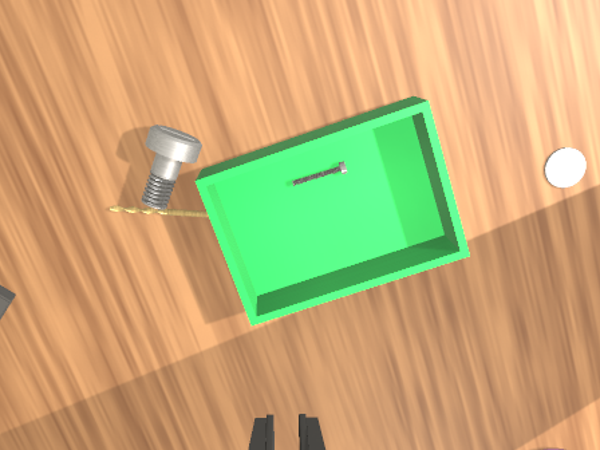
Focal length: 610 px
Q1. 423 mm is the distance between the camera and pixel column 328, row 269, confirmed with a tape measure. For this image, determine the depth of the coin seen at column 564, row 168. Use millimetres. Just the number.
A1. 413

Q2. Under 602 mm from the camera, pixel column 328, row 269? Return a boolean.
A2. True

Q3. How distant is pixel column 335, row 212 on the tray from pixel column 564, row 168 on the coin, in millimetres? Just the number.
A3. 154

